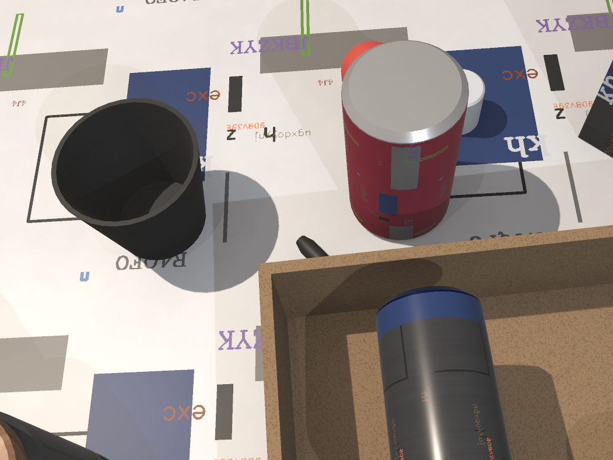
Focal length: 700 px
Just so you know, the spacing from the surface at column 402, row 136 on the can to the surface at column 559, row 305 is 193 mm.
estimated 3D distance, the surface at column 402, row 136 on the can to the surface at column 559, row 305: 193 mm.
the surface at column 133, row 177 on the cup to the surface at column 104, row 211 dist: 40 mm.
